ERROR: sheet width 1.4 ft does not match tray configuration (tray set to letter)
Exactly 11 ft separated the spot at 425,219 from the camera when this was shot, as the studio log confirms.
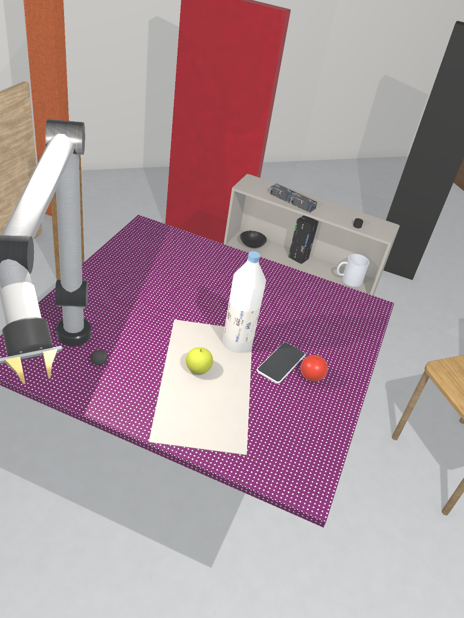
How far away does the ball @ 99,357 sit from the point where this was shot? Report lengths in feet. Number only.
5
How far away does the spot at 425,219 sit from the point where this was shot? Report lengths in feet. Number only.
11
